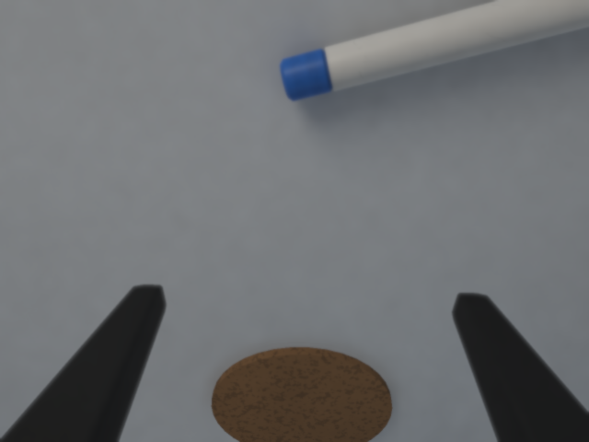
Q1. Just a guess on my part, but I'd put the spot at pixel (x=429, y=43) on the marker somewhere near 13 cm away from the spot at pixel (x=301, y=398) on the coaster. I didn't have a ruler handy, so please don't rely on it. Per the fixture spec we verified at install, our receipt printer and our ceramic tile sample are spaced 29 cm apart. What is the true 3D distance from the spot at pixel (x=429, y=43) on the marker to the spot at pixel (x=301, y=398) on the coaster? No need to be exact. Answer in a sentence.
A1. Measured point to point, the spot at pixel (x=429, y=43) on the marker and the spot at pixel (x=301, y=398) on the coaster are 17 cm apart.

